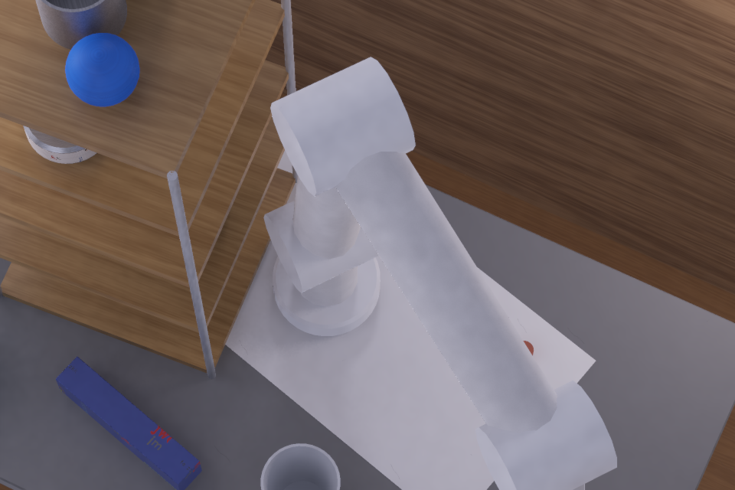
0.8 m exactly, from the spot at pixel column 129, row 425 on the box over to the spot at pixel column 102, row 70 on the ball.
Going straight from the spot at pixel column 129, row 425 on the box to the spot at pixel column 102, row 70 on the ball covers 0.8 m.
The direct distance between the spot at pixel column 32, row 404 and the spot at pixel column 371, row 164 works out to 0.86 m.
